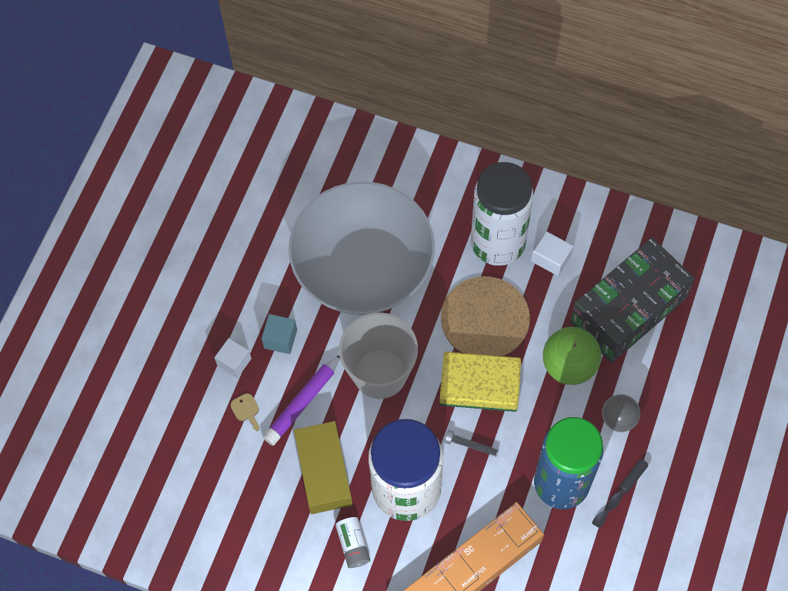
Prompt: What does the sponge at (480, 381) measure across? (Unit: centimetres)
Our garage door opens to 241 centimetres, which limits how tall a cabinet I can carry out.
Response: 6

